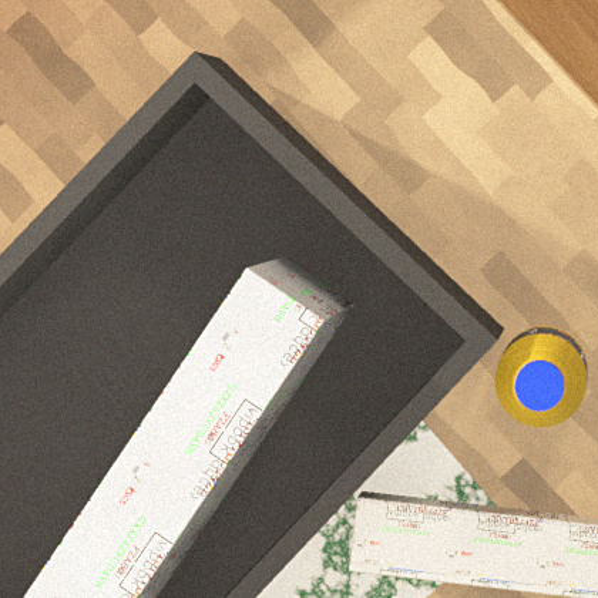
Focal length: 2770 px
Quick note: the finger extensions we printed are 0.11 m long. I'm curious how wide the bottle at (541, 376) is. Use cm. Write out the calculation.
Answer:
Depth ≈ 172.2 cm
Opposite edges: (496, 376), (587, 376)
Size in pixels = 587 - 496 = 91 px
True size = depth * size in pixels / focal length = 172.2 * 91 / 2770 = 5.7 cm
